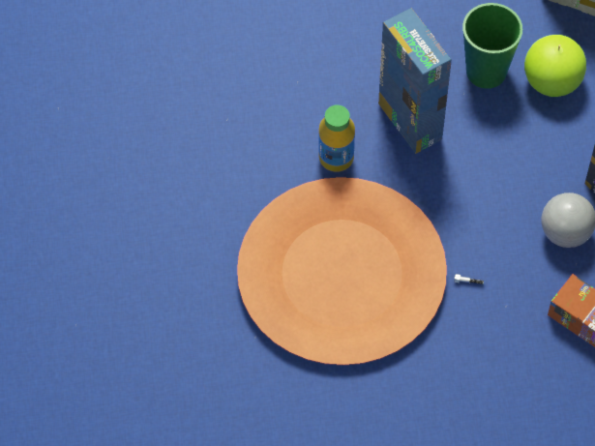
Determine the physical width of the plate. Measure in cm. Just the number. 25
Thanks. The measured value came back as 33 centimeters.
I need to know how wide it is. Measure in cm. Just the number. 33
